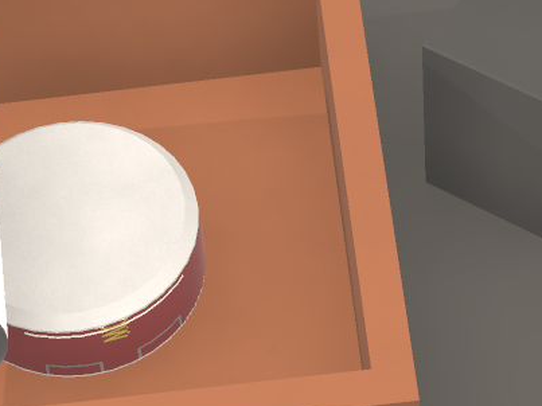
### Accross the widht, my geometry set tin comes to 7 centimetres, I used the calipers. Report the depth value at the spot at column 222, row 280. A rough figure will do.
88 centimetres

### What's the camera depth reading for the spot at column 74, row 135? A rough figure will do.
88 centimetres

